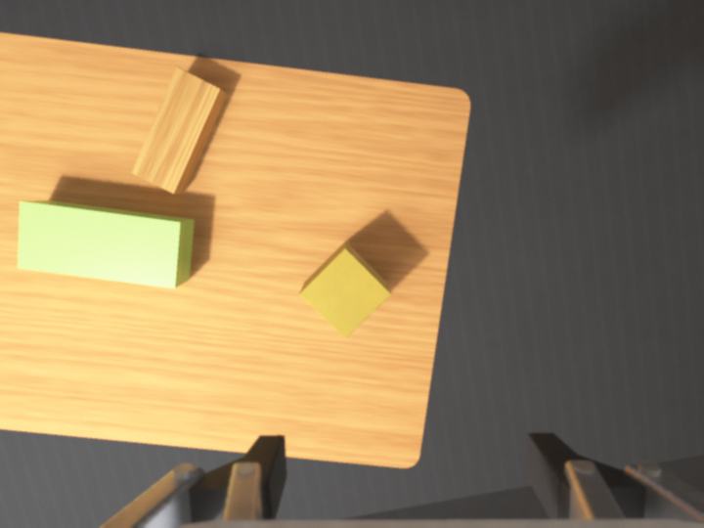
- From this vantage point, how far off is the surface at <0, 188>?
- Roughly 12.2 inches from the viewpoint.
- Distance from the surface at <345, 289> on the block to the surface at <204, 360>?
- Estimated: 4.7 inches.
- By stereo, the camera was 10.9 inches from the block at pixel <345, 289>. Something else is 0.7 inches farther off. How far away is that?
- That would be 11.6 inches.
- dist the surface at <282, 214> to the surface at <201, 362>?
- It comes to 4.5 inches.
